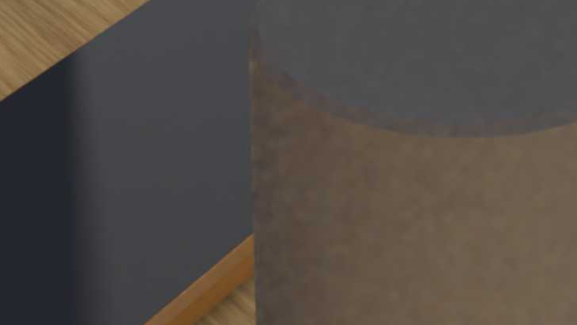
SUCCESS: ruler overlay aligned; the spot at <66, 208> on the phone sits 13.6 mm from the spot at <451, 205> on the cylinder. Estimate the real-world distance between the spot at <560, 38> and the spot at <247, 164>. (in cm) About 12.9 centimeters.
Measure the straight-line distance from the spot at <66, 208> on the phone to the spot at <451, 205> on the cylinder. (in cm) It looks closer to 13.6 centimeters, so I'd double-check that 13.6 mm.
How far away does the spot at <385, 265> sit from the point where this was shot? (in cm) About 30.9 centimeters.
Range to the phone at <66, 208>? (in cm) About 42.1 centimeters.
